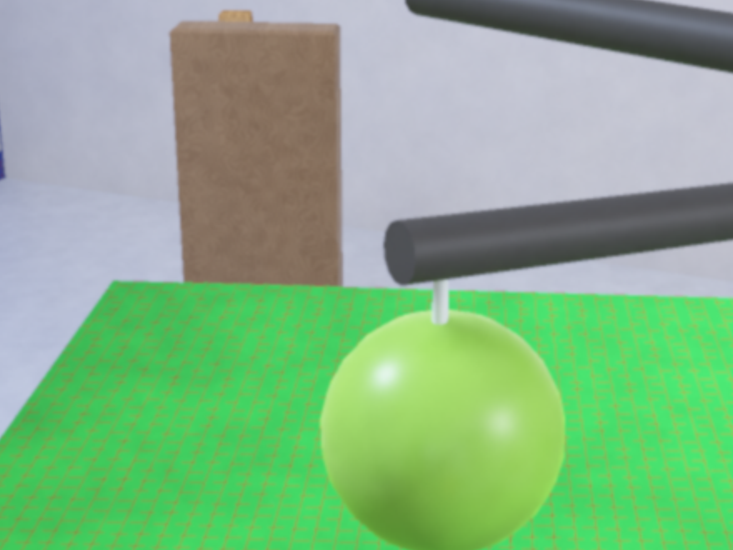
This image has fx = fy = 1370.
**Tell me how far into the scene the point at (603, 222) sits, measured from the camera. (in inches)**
9.3

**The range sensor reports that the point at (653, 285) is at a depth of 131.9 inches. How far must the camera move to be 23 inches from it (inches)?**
108.9

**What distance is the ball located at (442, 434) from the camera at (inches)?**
8.6

